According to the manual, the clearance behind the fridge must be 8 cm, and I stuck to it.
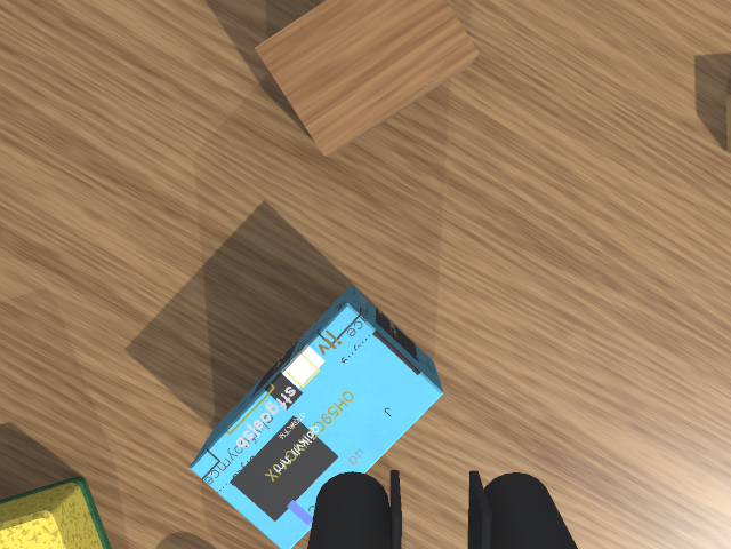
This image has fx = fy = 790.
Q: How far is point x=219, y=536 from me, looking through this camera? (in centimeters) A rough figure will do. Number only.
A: 33
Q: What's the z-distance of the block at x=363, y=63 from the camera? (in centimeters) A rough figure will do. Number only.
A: 27
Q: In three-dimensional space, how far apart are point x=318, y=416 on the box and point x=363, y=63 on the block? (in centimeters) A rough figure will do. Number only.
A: 12
